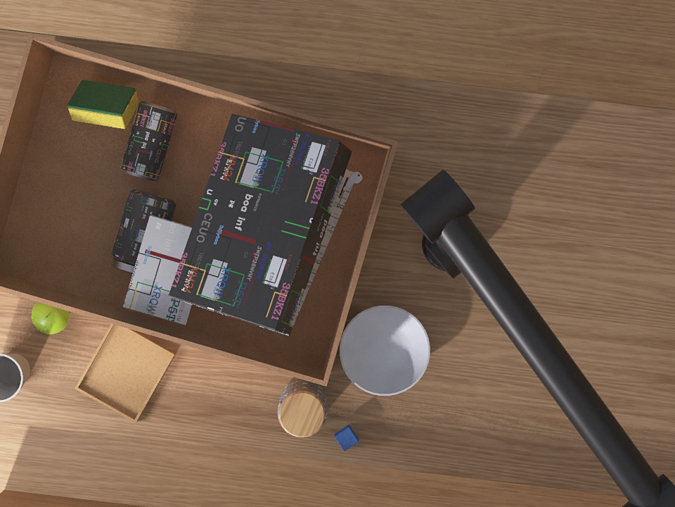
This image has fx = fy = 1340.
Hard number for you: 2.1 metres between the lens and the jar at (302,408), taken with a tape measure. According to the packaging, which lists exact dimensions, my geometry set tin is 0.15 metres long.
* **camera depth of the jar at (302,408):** 2.1 metres
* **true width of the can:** 0.06 metres
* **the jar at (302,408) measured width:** 0.08 metres
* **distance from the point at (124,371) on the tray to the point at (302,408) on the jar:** 0.33 metres
